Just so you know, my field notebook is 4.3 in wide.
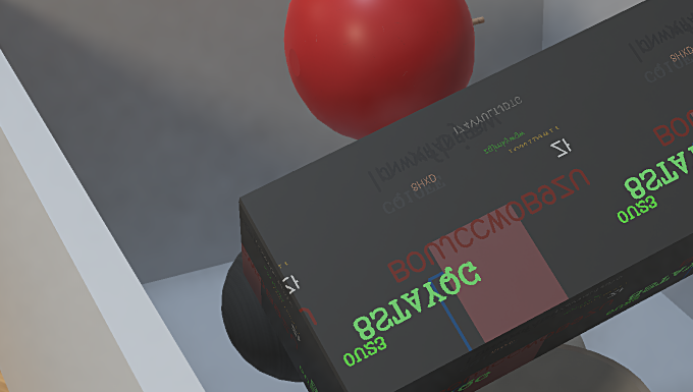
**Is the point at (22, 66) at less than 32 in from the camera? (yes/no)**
Yes.

